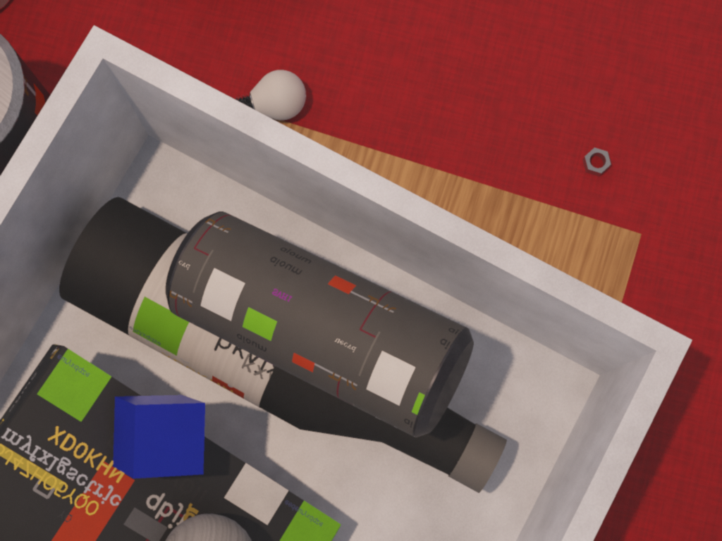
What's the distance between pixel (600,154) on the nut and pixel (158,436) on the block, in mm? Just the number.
290
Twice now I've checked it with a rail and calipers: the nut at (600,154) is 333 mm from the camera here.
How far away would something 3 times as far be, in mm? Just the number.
999
